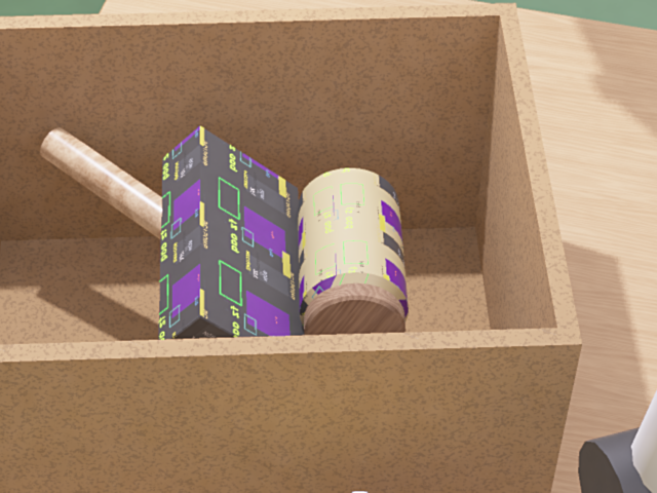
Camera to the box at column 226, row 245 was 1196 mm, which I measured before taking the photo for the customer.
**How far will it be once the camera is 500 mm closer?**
That comes to 696 mm.

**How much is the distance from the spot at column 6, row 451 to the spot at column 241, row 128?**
A straight line from the spot at column 6, row 451 to the spot at column 241, row 128 would be 384 mm long.

